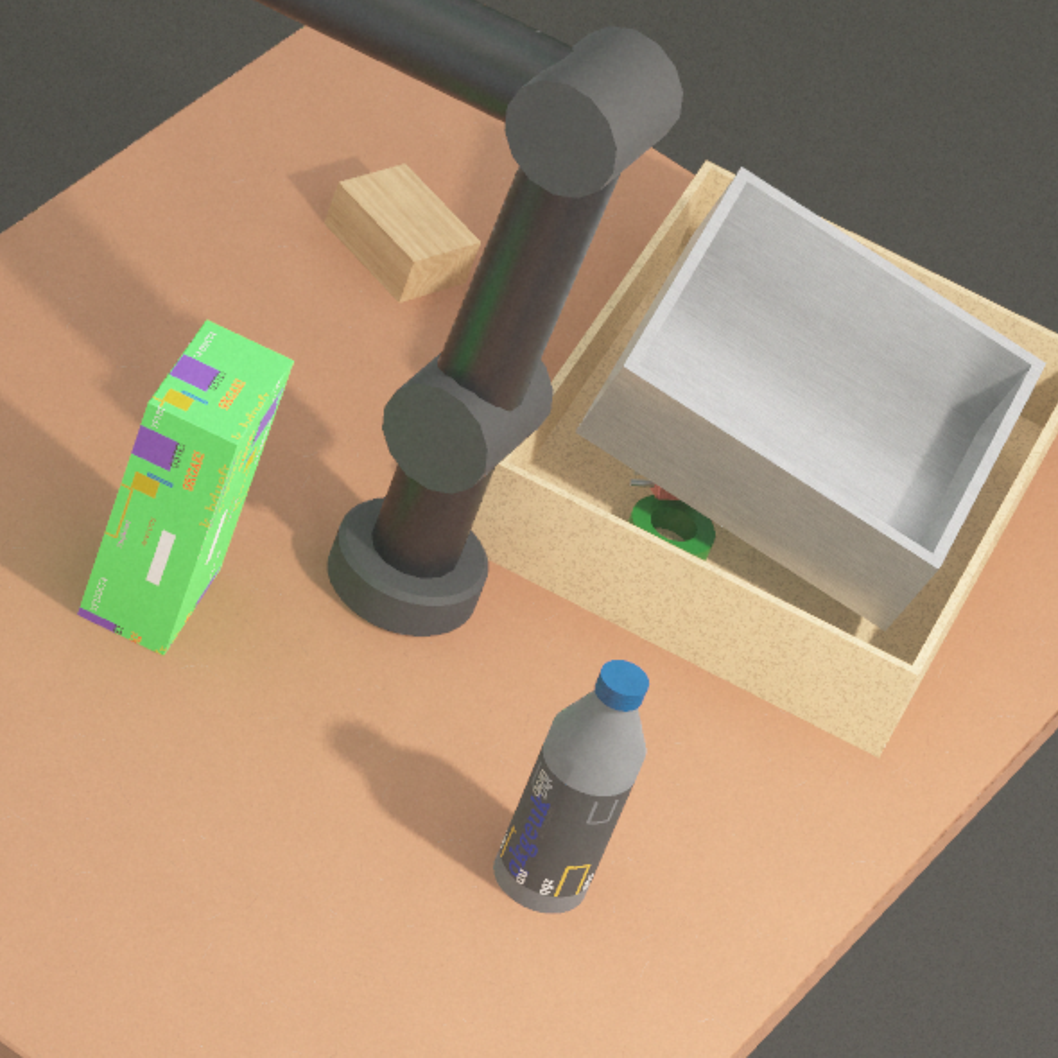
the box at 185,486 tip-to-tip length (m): 0.2
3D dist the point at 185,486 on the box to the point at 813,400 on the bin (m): 0.51
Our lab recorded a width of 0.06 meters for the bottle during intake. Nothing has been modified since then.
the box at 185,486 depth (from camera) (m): 3.41
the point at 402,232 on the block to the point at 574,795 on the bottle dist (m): 0.61
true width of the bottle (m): 0.06
